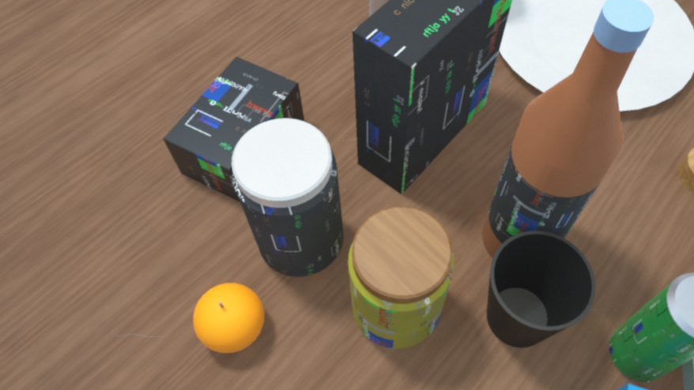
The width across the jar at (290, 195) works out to 0.08 m.
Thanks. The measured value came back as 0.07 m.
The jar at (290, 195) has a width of 0.07 m.
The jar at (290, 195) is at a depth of 0.39 m.
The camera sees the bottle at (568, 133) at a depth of 0.36 m.
